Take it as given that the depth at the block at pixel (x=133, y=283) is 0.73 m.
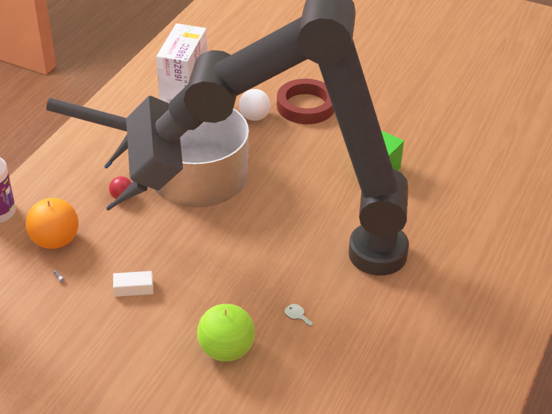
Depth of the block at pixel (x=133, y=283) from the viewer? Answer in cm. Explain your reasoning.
Depth = 73.0 cm, as given
There's nothing to calculate: the depth is 73.0 cm.
